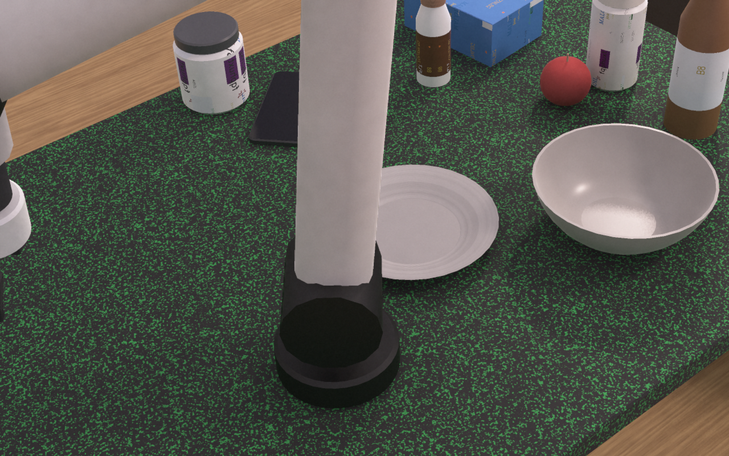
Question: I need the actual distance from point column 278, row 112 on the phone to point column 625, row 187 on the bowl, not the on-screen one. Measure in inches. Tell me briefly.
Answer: Close to 16.4 in.

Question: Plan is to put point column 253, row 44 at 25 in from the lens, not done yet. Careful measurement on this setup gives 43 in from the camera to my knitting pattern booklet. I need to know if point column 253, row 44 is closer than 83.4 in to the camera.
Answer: No

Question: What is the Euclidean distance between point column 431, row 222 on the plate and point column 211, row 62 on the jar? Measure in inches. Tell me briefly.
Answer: Roughly 13.1 in.

